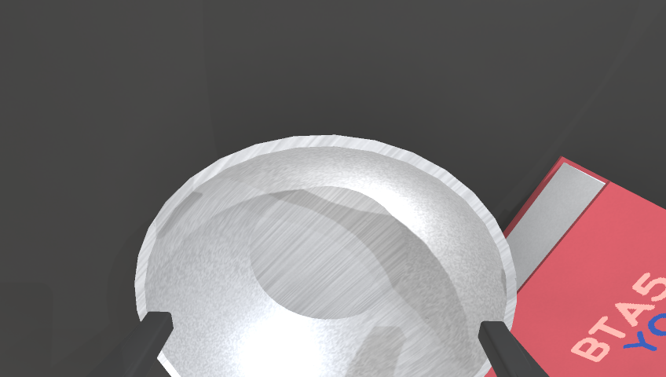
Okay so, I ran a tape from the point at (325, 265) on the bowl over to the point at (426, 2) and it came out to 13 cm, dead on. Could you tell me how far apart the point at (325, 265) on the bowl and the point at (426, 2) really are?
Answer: I get 13 cm.
